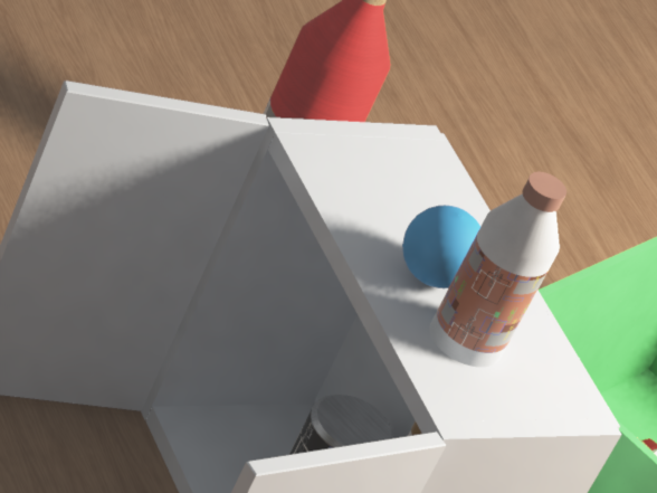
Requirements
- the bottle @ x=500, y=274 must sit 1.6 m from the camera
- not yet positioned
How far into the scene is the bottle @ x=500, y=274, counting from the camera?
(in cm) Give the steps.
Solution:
True size ≈ 5.9 cm
Endpoints: (469, 249), (539, 286)
Size in the image = √((539 − 469)² + (286 − 249)²) = 79 px
Focal length ≈ 2820 px
Distance from the camera = focal length × true size ÷ size in the image = 2820 × 5.9 ÷ 79 = 210.6 cm
